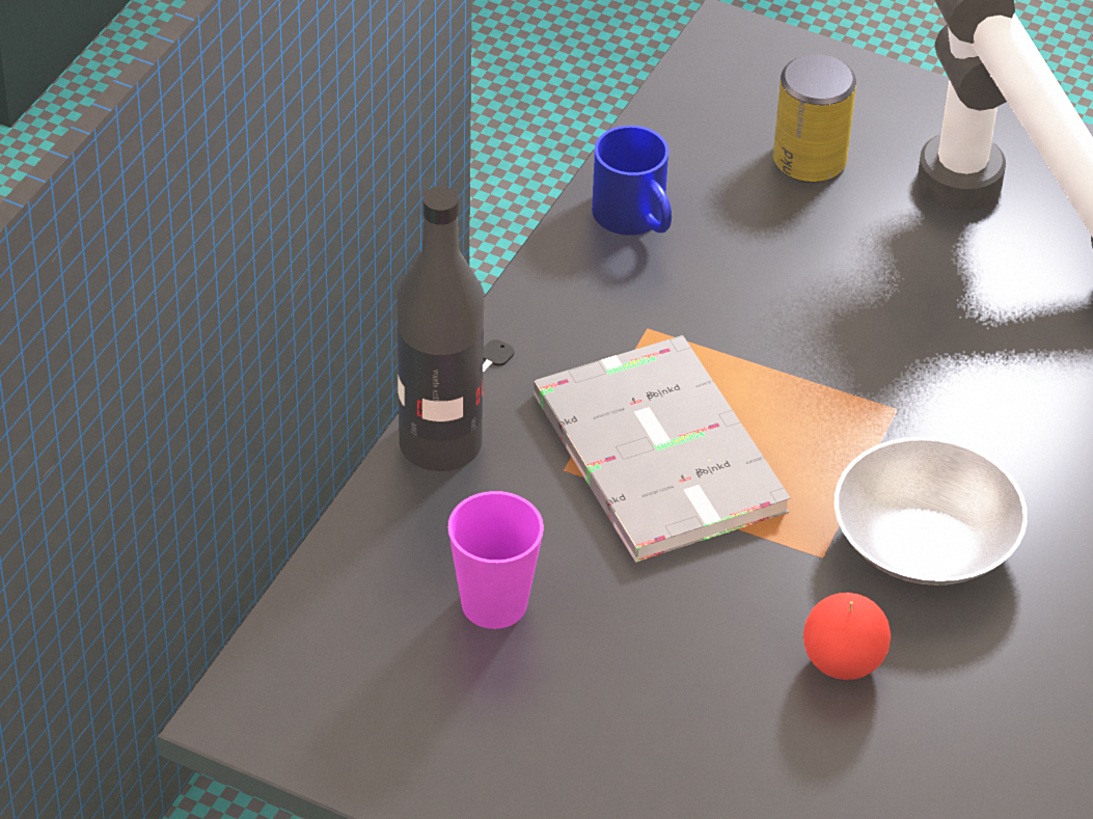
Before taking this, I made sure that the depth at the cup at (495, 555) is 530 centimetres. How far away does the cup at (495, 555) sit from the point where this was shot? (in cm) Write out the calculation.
Distance from the camera ≈ 530.0 cm (from the question)
There's nothing to calculate: the depth is 530.0 cm.
